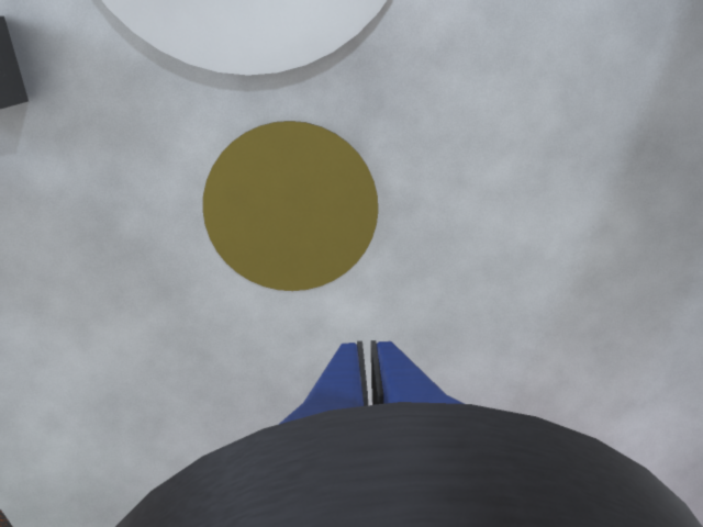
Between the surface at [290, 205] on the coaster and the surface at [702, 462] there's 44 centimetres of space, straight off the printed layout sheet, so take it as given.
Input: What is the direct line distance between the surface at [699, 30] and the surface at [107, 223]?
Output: About 44 centimetres
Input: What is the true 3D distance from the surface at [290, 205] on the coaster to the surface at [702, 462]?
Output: 44 centimetres
